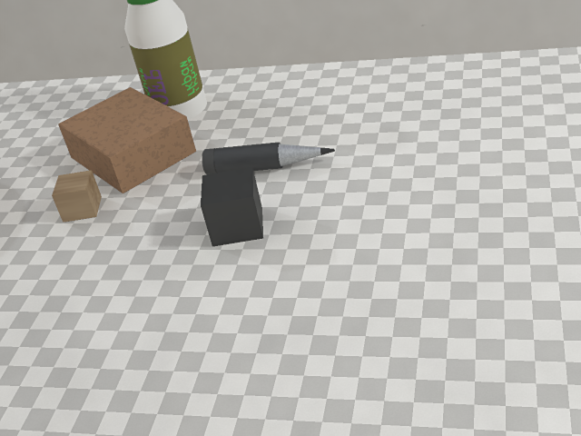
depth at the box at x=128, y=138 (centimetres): 57
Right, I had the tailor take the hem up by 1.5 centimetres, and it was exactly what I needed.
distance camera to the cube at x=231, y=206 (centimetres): 49
